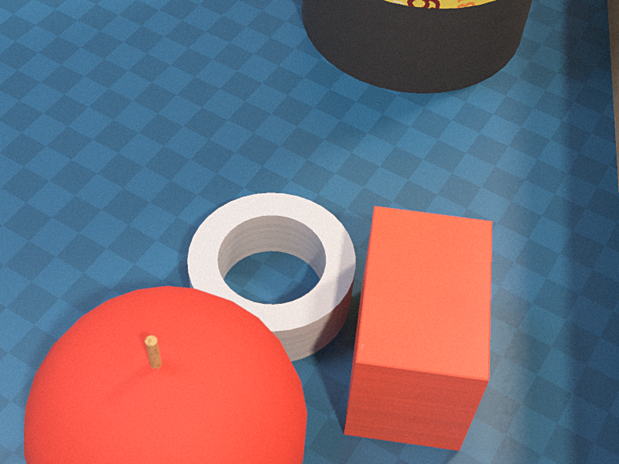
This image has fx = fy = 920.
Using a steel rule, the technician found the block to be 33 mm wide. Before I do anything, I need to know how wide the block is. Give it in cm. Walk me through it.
Physical size ≈ 3.3 cm (as stated)
No estimate is needed, so the answer is 3.3 cm.
